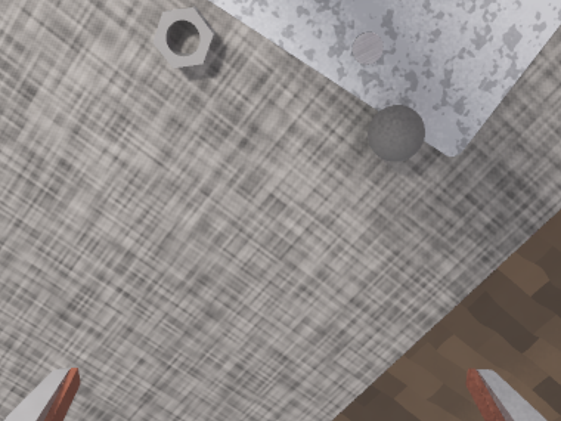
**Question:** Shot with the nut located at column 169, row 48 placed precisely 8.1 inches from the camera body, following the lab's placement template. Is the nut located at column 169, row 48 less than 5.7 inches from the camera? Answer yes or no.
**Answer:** No.

